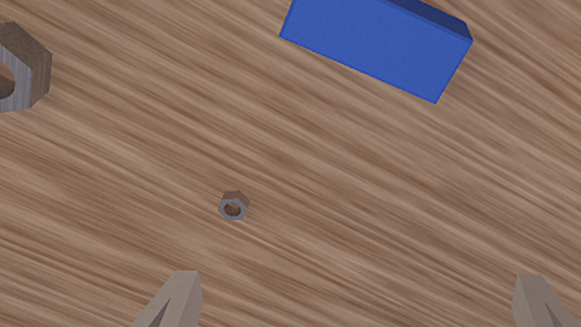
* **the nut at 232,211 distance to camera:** 28.2 cm.
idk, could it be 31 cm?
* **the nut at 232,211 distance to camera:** 28.2 cm.
